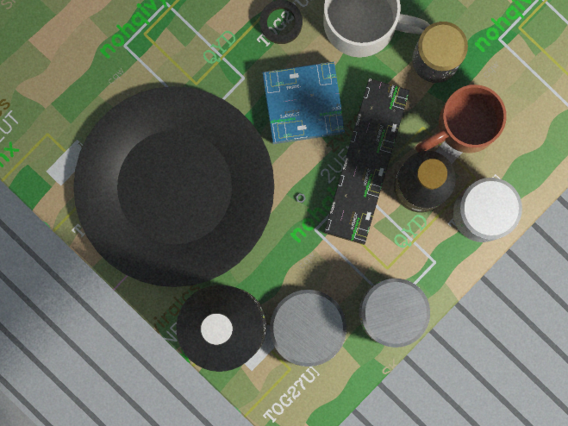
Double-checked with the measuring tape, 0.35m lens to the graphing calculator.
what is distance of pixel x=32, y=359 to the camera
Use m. 3.35
